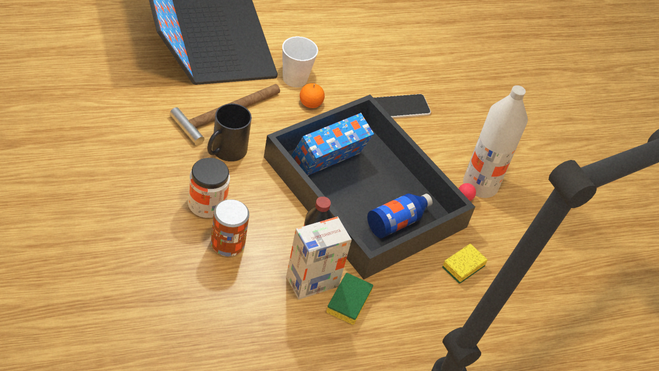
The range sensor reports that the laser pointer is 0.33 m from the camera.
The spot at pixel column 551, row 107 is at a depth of 2.6 m.
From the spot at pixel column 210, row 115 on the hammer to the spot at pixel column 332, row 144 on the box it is 0.3 m.
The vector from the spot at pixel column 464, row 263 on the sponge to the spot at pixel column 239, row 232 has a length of 0.5 m.
